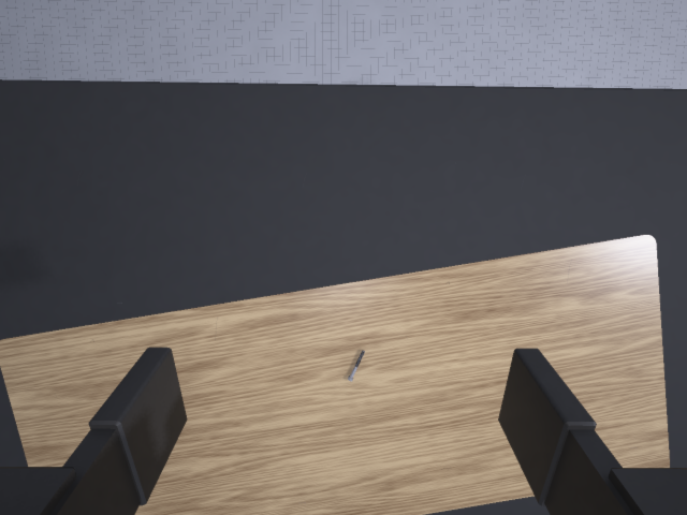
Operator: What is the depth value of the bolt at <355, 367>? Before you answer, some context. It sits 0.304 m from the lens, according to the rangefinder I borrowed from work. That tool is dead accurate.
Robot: 0.304 m
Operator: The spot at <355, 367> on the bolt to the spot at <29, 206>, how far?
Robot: 0.288 m
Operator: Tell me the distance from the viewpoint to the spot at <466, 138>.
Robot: 0.29 m
